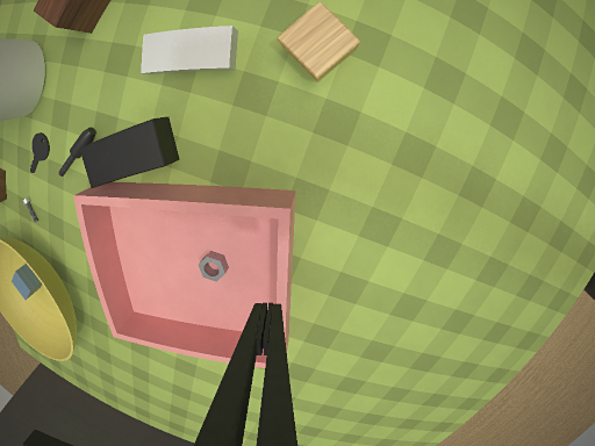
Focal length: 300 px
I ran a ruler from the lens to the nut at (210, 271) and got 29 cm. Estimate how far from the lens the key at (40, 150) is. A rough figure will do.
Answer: 26 cm.
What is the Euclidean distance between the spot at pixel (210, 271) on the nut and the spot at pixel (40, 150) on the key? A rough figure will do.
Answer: 26 cm.
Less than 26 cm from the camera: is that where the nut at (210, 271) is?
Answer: Nope.
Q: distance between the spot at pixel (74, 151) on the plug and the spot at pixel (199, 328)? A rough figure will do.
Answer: 24 cm.
